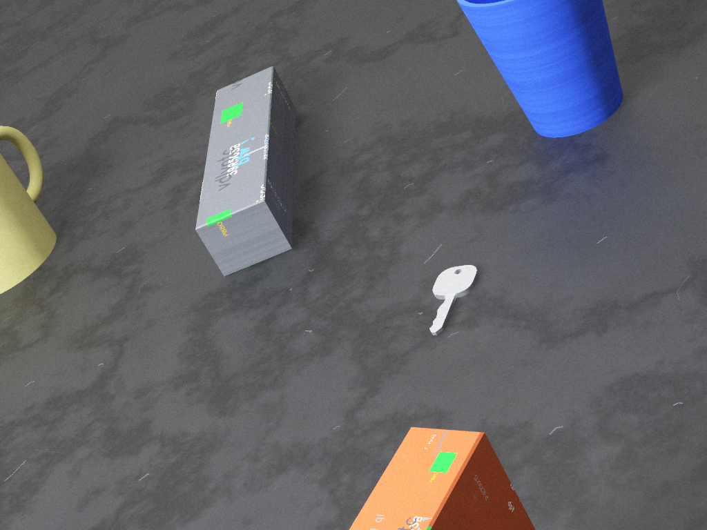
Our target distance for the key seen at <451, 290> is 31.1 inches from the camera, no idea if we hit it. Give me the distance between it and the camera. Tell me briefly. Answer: The camera is 24.5 inches from the key seen at <451, 290>.
